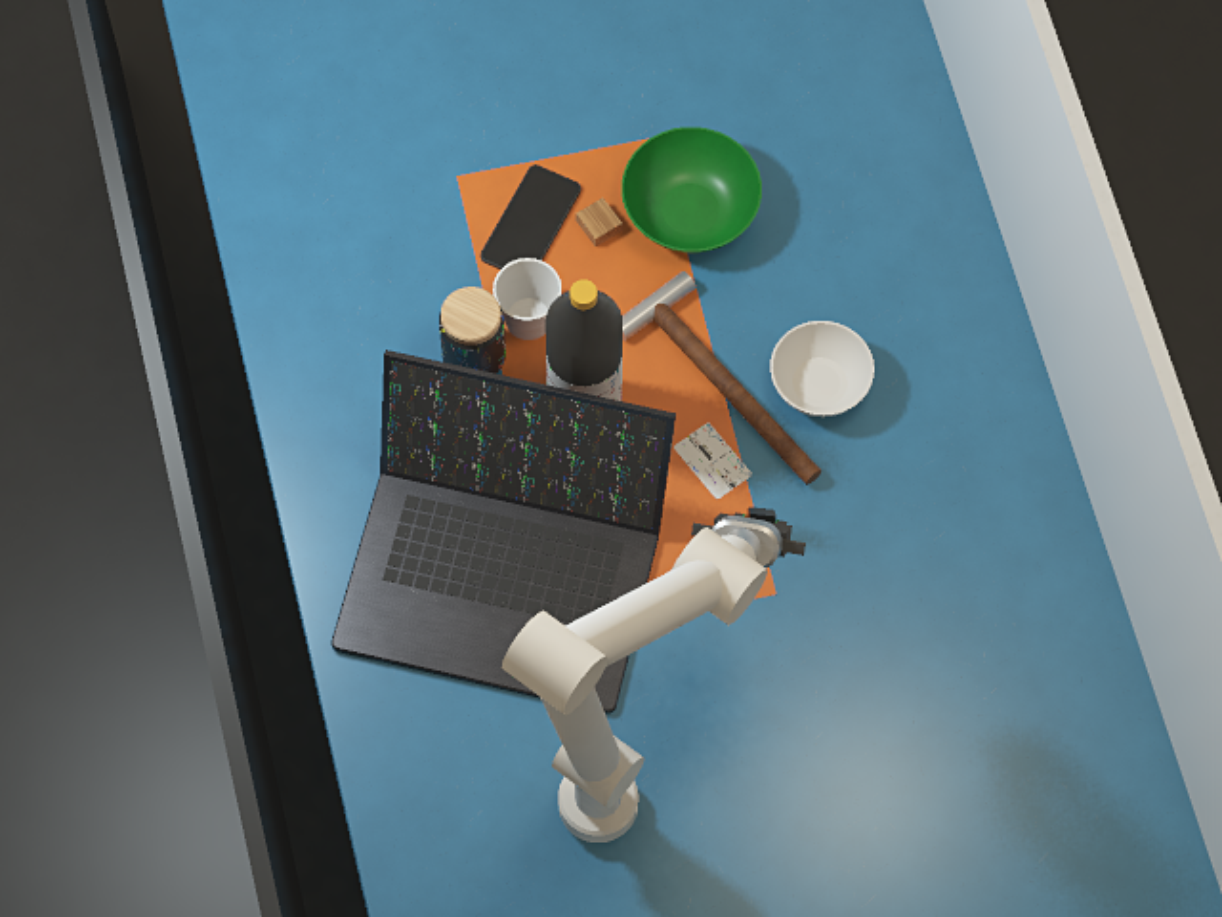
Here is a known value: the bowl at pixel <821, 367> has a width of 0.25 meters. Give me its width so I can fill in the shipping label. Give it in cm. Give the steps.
Actual size ≈ 25.0 cm, as given
There's nothing to calculate: the width is 25.0 cm.
